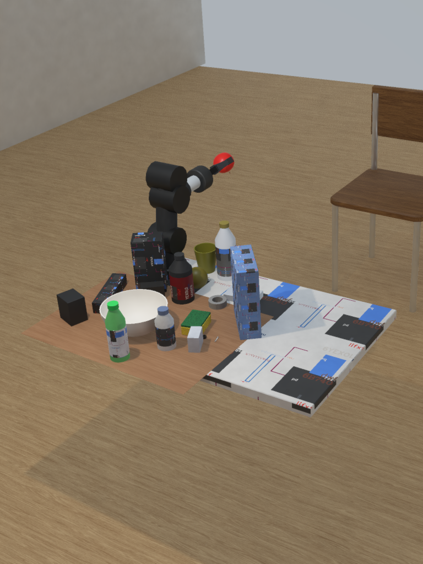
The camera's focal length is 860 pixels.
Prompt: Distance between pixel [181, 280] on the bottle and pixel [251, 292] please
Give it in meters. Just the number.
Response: 0.3

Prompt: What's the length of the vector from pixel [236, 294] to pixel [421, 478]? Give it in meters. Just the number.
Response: 0.99

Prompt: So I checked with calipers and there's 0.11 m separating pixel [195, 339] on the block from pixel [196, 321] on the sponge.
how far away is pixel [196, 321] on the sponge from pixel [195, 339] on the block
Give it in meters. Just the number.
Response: 0.11

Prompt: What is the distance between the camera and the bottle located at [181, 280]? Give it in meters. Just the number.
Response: 2.56

